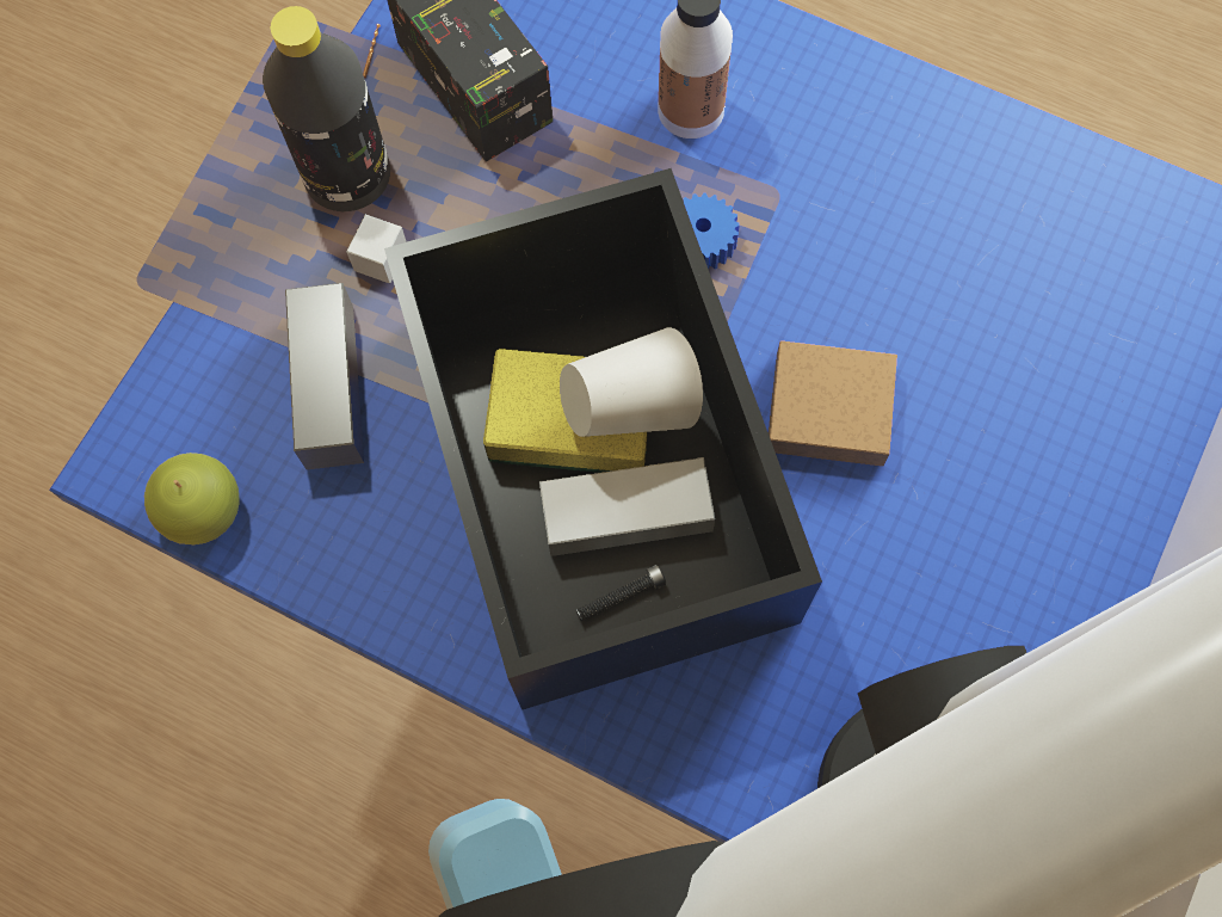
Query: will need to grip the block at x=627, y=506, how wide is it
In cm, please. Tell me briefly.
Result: 5.1cm wide.
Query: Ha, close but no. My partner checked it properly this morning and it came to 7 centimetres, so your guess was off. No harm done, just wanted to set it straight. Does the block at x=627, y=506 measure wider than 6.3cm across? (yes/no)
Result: Yes
